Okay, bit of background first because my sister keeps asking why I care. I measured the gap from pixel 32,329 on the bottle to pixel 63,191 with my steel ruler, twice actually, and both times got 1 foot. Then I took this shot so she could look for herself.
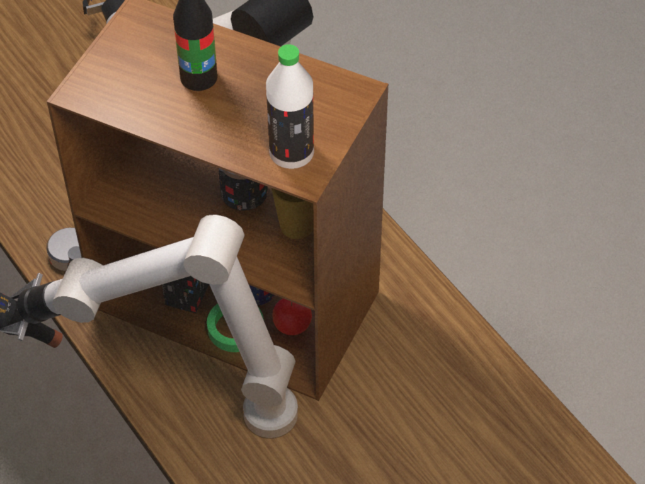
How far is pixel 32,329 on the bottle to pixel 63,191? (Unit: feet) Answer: 1 foot.
